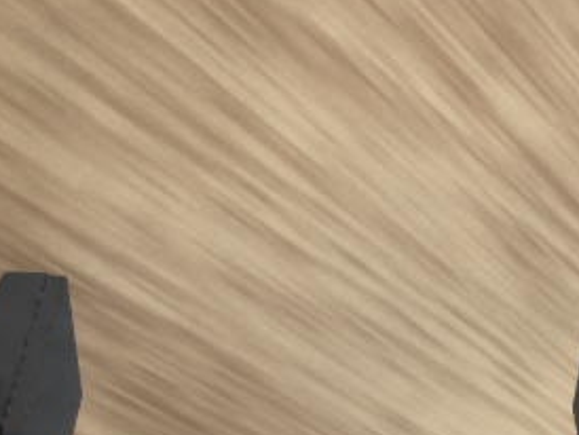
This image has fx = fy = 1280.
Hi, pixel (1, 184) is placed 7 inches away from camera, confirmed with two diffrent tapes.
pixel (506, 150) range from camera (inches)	8.2
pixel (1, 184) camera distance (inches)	7
